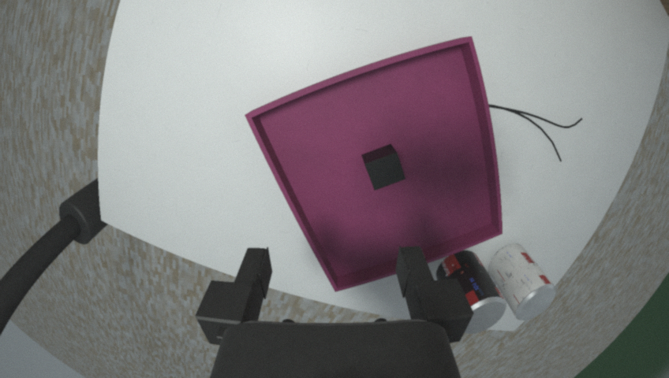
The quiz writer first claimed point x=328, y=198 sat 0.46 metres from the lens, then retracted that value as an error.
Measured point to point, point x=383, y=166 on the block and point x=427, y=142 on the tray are 0.07 metres apart.
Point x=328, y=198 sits 0.35 metres from the camera.
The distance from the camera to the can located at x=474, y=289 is 0.32 metres.
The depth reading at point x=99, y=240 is 1.15 metres.
